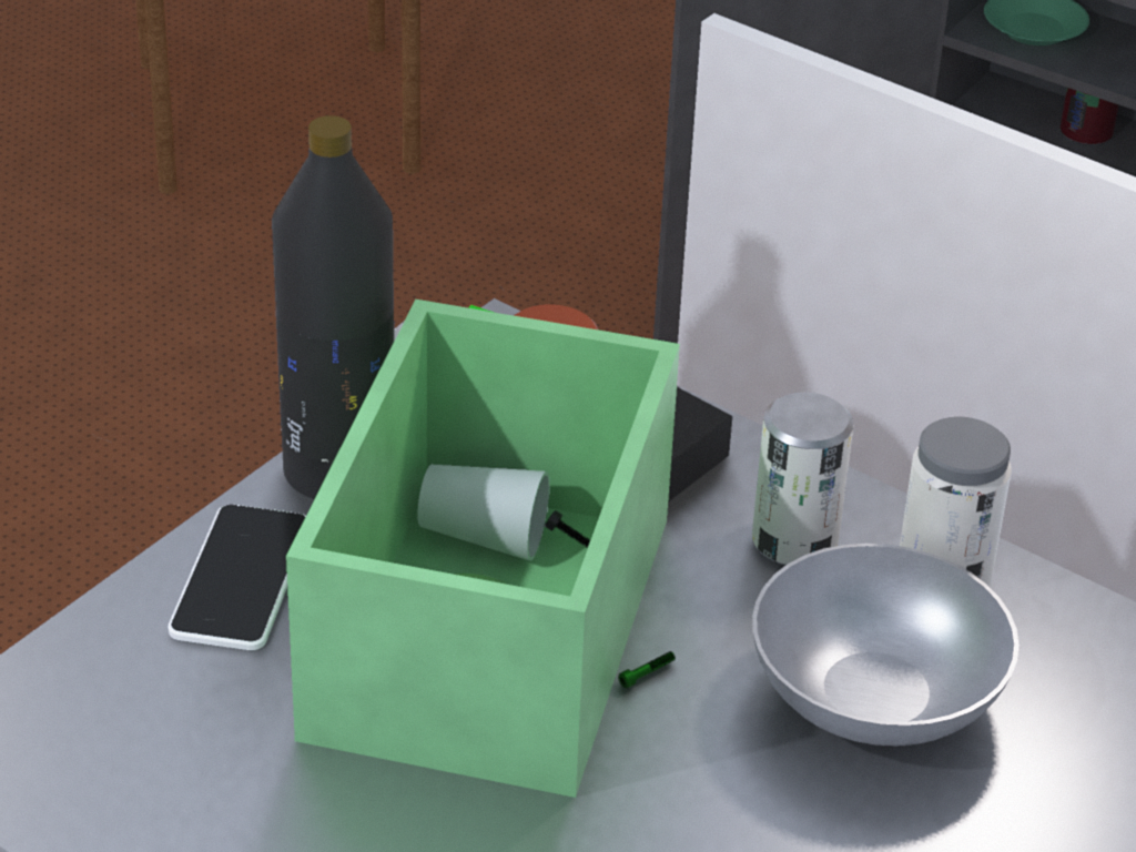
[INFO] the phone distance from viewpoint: 1.9 meters.
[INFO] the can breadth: 0.07 meters.
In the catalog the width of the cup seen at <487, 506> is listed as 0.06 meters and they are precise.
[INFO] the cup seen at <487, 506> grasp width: 0.06 meters.
